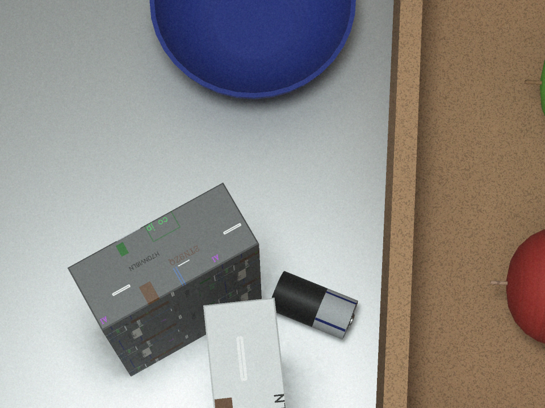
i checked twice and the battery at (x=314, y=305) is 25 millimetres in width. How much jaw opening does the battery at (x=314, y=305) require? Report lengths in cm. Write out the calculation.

Physical span = 2.5 cm, as given
There's nothing to calculate: the width is 2.5 cm.
